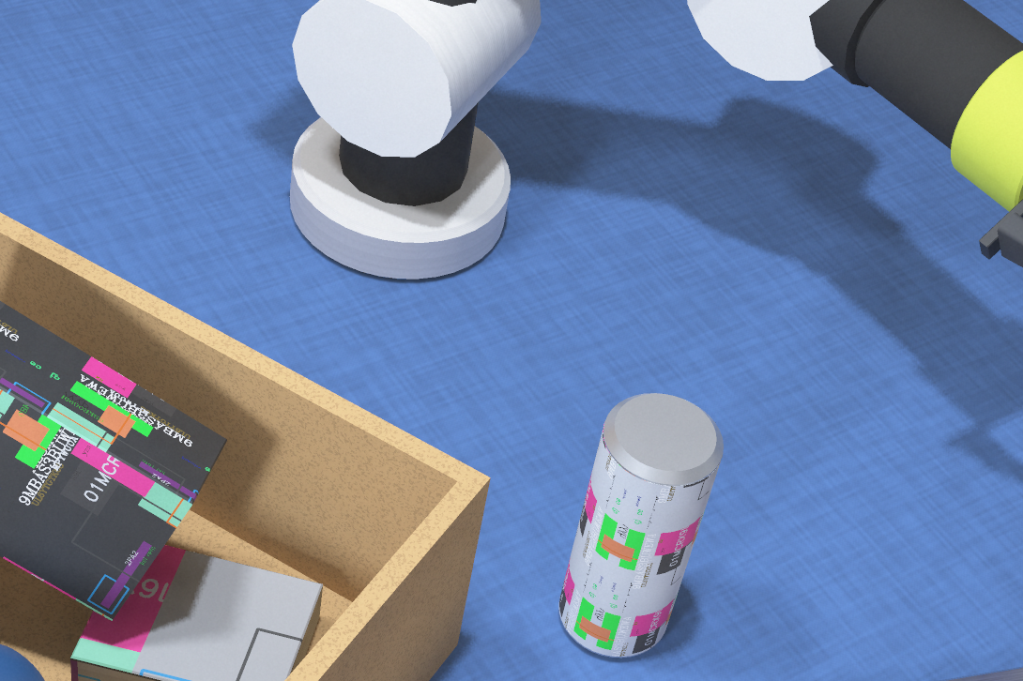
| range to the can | 82.3 cm. |
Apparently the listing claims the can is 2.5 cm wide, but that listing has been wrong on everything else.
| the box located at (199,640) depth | 82.5 cm. |
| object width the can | 5.2 cm. |
